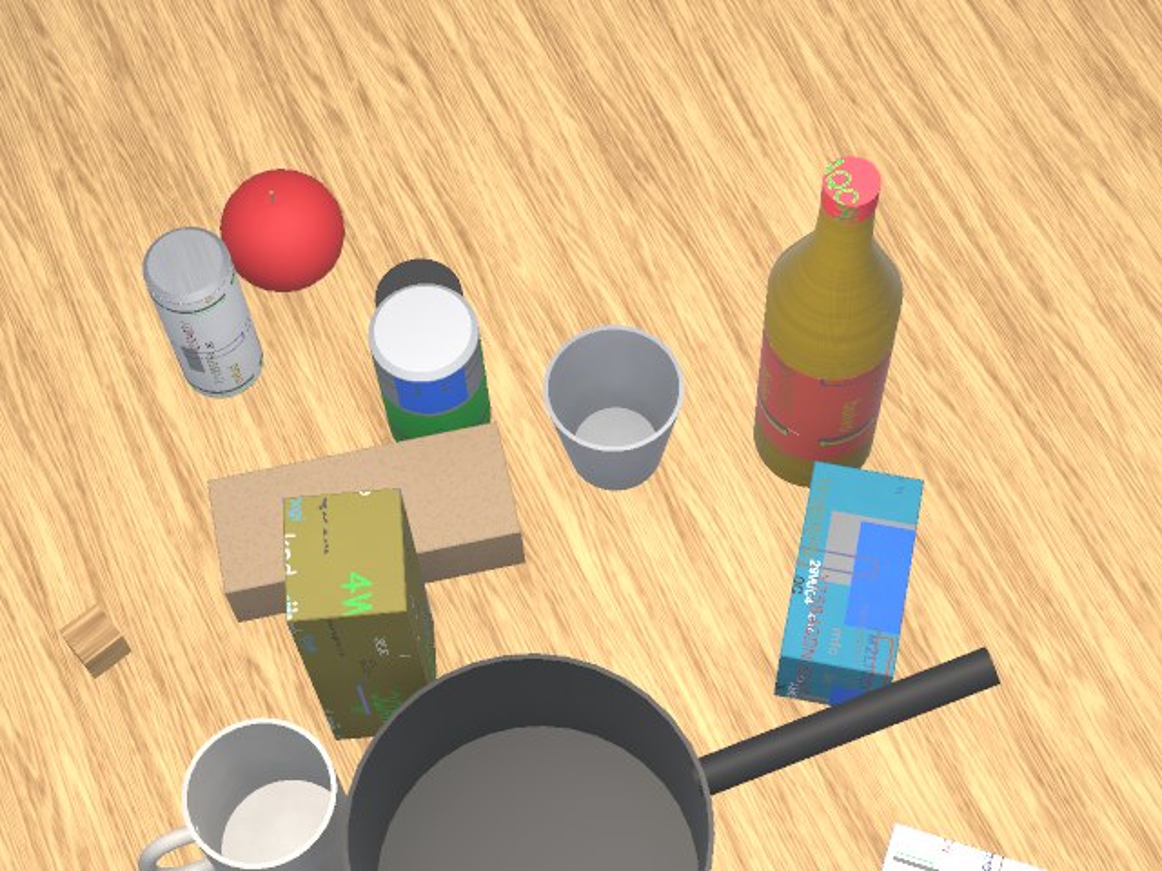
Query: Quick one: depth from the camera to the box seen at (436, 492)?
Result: 1.34 m
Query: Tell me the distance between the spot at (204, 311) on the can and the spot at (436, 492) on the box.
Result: 0.18 m
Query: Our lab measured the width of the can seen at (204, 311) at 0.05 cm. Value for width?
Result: That 0.05 cm doesn't fit this picture. I'd estimate 0.05 m.
